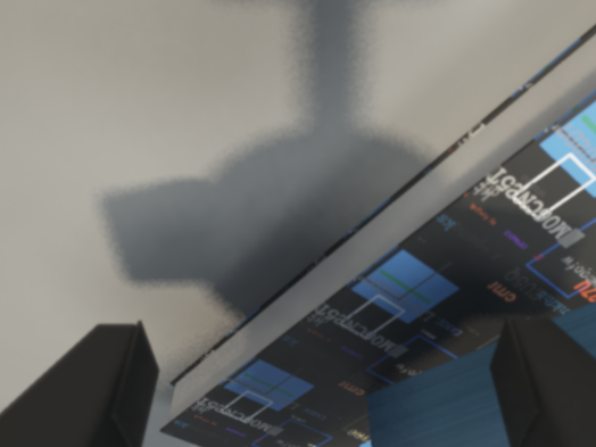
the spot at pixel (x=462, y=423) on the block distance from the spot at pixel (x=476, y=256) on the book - 5 cm
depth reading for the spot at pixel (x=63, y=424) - 8 cm
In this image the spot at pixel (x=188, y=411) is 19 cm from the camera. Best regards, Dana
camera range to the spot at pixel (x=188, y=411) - 19 cm
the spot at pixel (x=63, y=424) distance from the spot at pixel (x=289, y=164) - 9 cm
